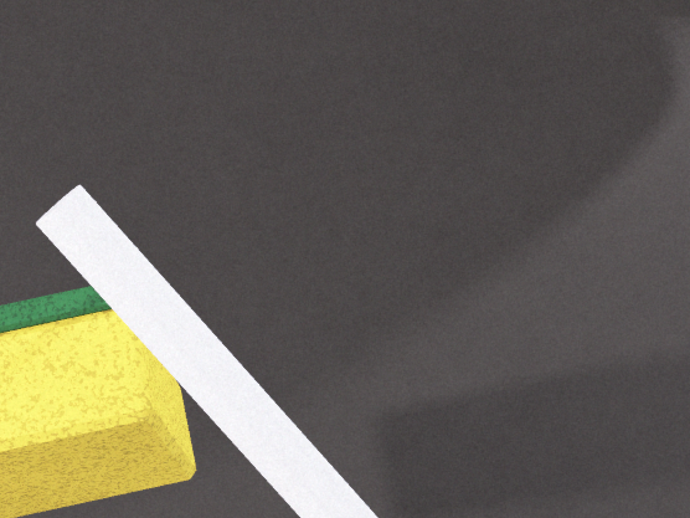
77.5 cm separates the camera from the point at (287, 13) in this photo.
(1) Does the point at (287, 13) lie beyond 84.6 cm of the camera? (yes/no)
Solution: No.
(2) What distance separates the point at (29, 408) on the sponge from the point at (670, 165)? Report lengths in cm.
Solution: 32.5
